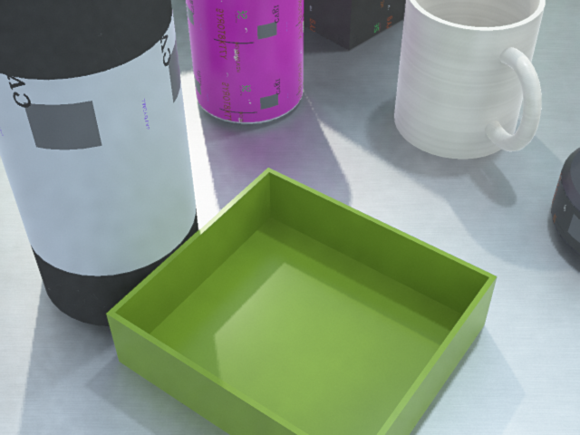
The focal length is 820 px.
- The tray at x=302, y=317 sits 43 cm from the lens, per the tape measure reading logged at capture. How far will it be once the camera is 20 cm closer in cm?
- 23 cm
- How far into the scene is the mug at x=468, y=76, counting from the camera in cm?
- 48 cm
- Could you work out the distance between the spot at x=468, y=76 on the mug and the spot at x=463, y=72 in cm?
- 0.4 cm
